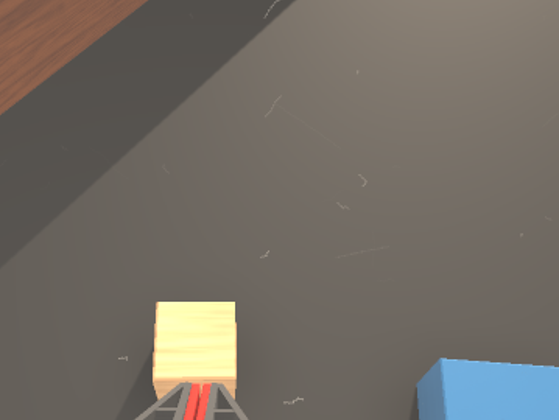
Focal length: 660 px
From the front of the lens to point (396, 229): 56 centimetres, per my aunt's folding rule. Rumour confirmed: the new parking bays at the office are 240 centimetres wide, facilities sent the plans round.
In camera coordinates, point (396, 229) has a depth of 56 centimetres.
